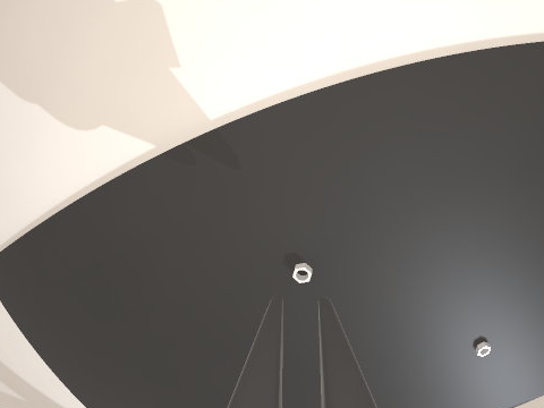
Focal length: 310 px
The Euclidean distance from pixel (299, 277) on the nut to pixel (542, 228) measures 150 millimeters.
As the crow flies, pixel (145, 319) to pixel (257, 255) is 109 millimeters.
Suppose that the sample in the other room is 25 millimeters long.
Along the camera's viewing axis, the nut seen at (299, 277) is 171 millimeters out.
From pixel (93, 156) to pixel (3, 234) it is 157 millimeters.
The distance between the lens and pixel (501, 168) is 132 millimeters.
